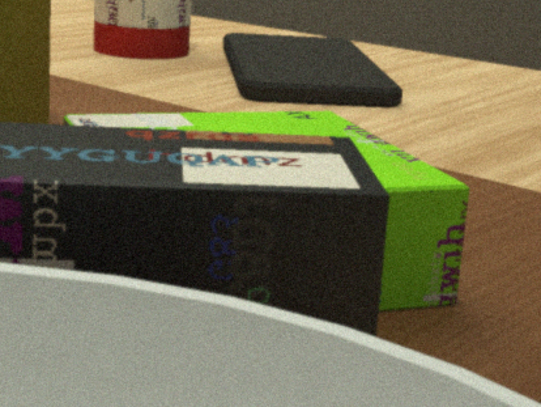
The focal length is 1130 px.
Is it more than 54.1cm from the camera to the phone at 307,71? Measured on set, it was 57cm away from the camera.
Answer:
Yep.
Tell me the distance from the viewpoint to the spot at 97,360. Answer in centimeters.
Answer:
16.5
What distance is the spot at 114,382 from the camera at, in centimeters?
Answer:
16.3
